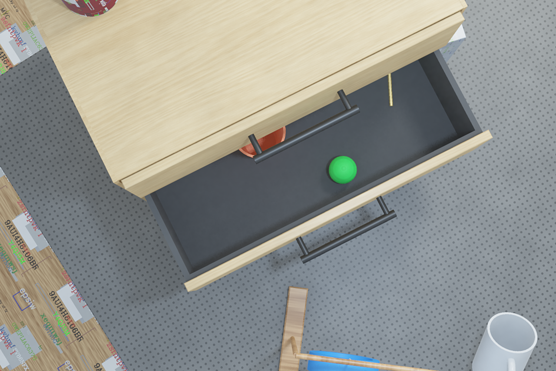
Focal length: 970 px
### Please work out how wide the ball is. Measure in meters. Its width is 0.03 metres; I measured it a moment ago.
0.03 metres

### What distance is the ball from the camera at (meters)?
1.06 metres

